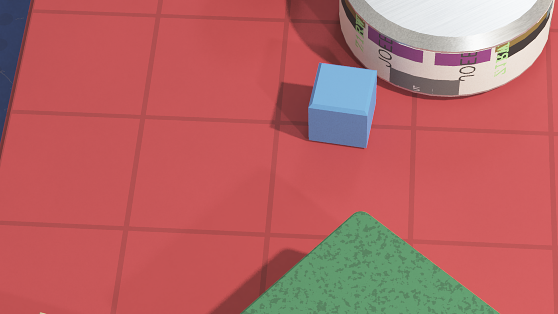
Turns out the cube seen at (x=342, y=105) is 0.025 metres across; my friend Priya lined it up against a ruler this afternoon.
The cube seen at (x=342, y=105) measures 0.025 metres across.
